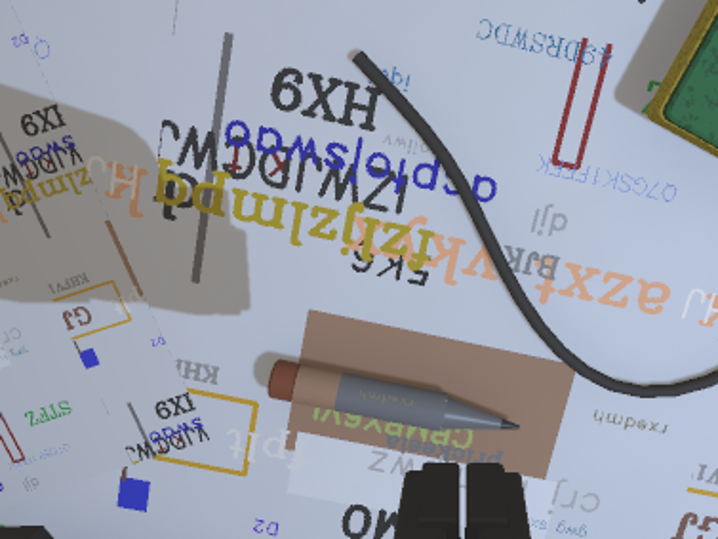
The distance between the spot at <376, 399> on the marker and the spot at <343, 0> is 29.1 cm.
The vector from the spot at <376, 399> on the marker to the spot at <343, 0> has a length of 29.1 cm.
